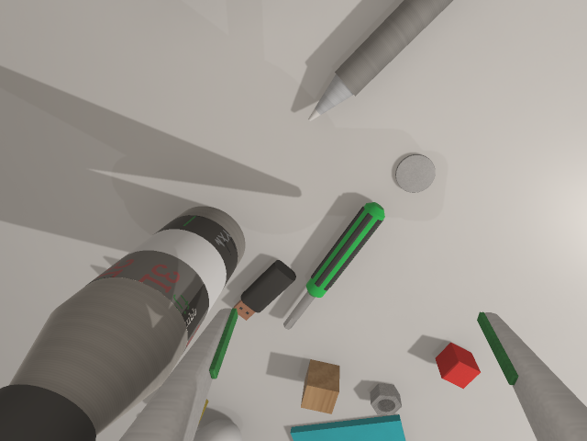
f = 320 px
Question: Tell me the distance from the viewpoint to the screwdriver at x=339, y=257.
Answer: ~17.9 cm

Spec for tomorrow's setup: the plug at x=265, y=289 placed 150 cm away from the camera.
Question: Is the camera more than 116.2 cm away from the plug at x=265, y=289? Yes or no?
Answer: no

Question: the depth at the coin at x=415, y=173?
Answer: ~16.5 cm

